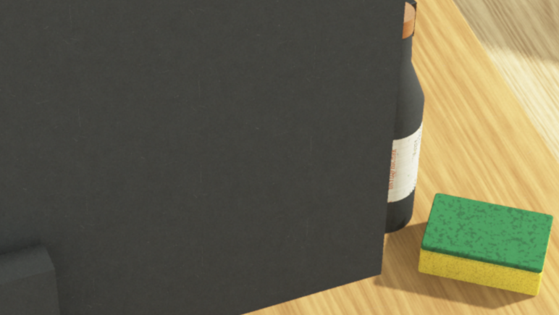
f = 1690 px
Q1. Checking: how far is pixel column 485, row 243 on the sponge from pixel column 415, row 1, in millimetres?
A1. around 325 mm

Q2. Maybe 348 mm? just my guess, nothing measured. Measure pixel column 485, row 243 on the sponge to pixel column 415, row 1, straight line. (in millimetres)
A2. around 325 mm

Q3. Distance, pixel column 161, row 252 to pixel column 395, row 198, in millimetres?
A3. around 369 mm

